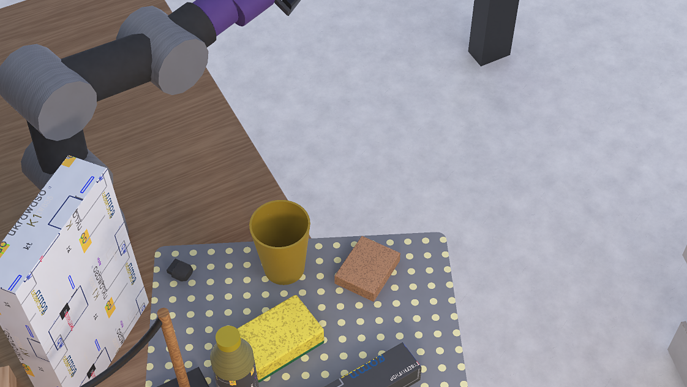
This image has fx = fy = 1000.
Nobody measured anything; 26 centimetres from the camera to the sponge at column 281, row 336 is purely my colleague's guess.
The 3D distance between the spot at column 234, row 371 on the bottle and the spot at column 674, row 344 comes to 142 centimetres.
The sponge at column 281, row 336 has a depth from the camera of 136 centimetres.
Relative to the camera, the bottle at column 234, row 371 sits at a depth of 124 centimetres.
